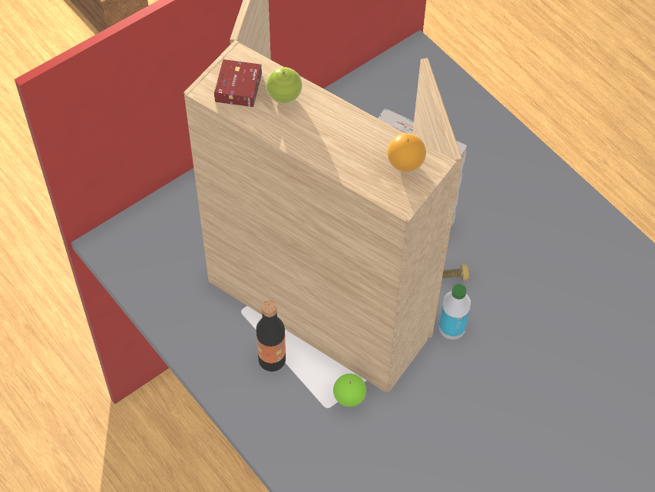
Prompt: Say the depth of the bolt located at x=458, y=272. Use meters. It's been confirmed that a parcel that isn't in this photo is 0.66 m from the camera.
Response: Close to 2.87 m.

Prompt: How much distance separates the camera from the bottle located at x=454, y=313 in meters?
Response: 2.71 m.

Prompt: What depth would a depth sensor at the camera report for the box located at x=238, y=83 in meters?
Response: Estimated at 2.3 m.

